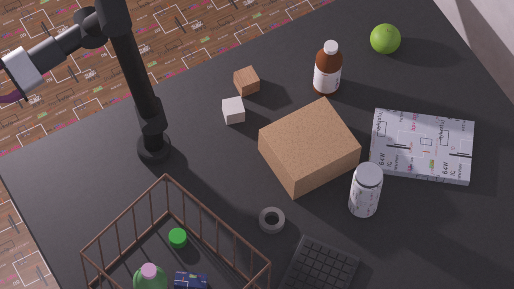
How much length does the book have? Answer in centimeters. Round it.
The true length of the book, not its pixel size, is 22 cm.
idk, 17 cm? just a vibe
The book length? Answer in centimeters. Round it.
The longest visible dimension of the book is 22 cm.
